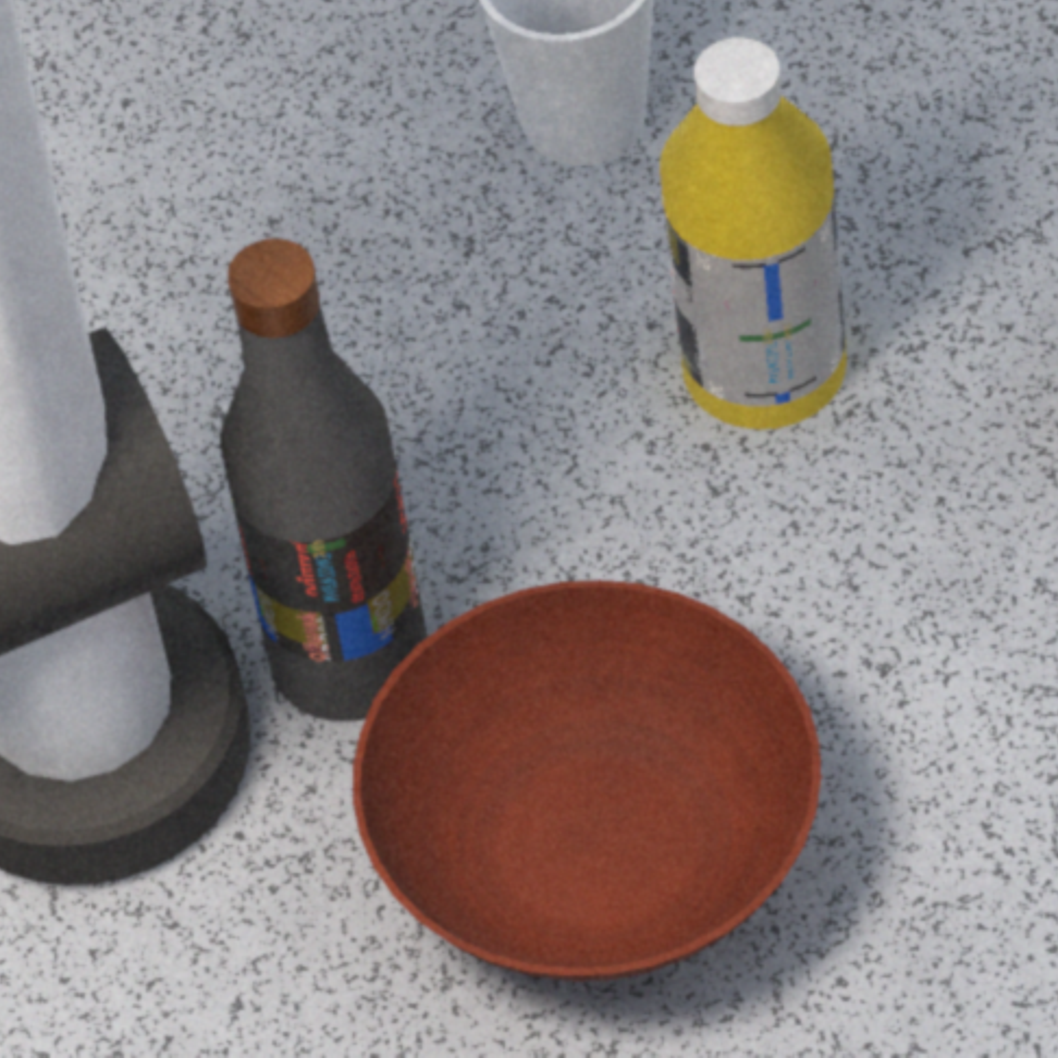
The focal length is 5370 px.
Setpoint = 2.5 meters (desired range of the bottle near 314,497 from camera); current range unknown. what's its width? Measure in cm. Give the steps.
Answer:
Distance from the camera: about 188.6 cm
Edge pixels: (231, 498), (394, 461)
Size in pixels = sqrt((394 - 231)^2 + (498 - 461)^2) = 167 px
Actual size = distance from the camera * size in pixels / focal length = 188.6 * 167 / 5370 = 5.9 cm
